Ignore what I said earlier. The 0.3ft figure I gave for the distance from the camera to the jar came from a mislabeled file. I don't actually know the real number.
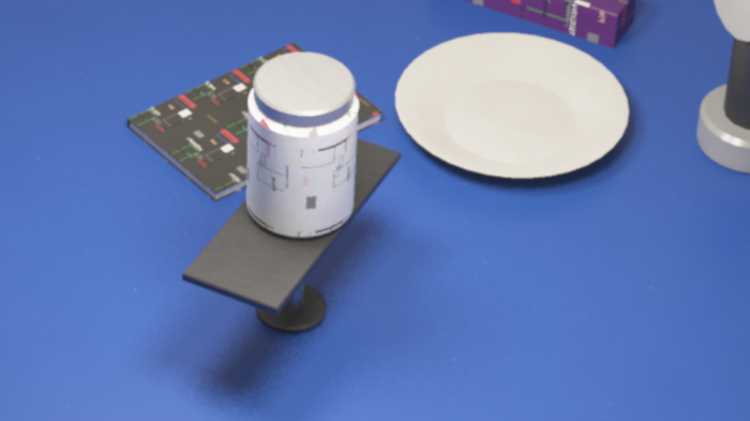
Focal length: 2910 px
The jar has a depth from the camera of 7.3ft.
